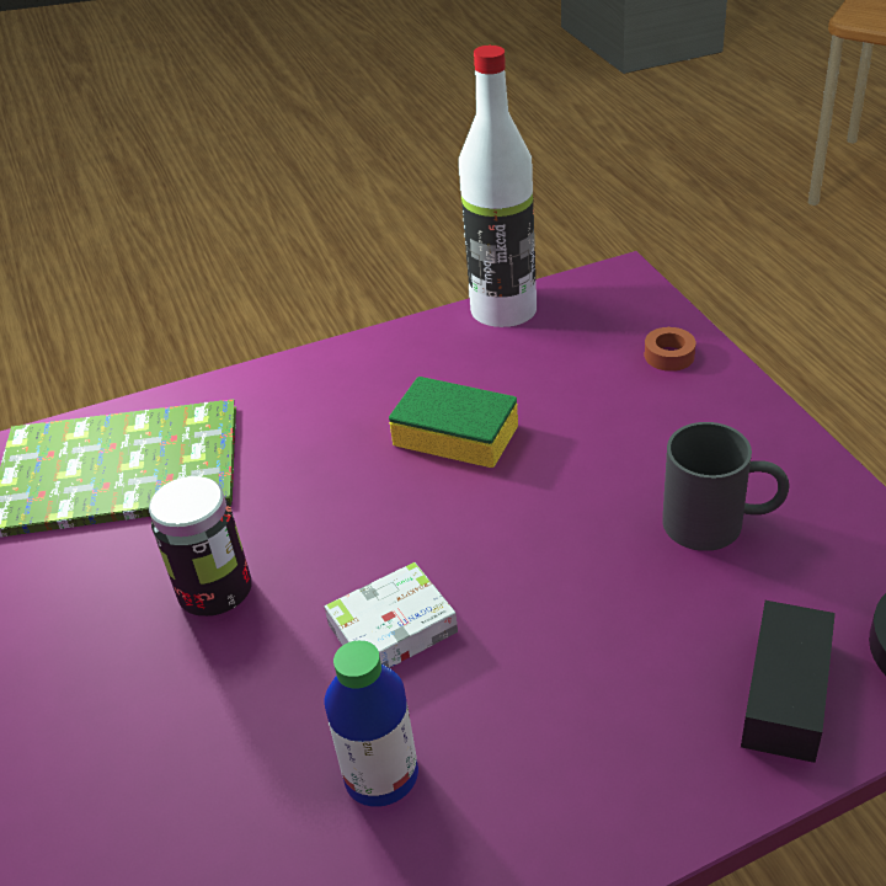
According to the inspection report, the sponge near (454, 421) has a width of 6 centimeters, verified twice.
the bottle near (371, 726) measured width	4 centimeters.
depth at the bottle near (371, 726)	59 centimeters.
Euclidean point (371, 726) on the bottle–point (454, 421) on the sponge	31 centimeters.
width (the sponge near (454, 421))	6 centimeters.
